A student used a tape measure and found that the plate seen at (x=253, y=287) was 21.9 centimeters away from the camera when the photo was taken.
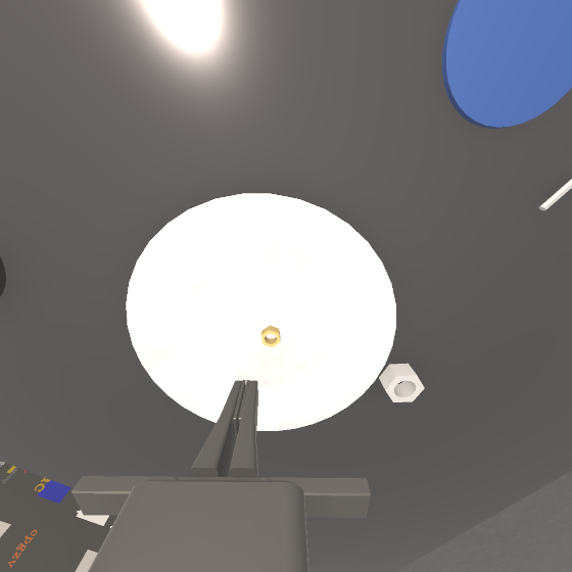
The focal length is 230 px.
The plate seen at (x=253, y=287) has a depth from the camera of 21.9 centimeters.
